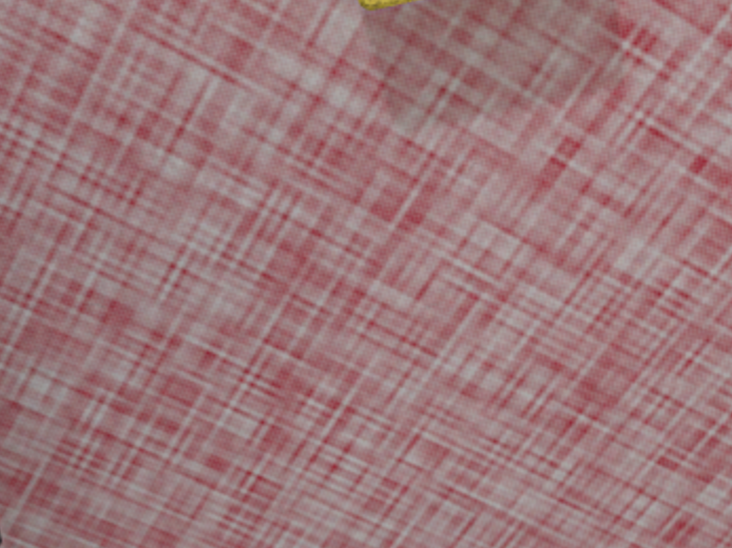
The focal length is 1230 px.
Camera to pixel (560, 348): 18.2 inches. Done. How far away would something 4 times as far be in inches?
72.8 inches
